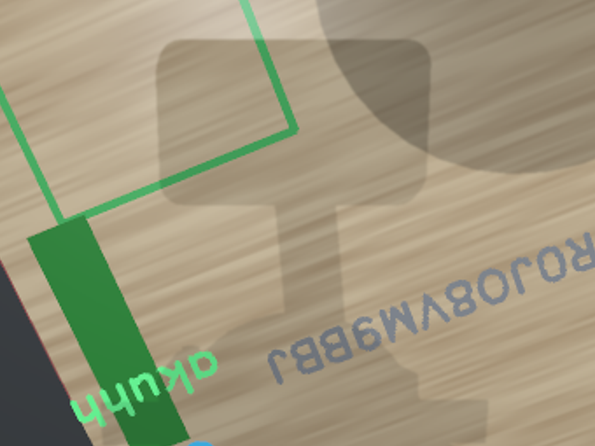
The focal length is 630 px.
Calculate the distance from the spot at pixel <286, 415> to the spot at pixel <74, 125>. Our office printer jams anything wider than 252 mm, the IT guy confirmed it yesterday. approx. 98 mm
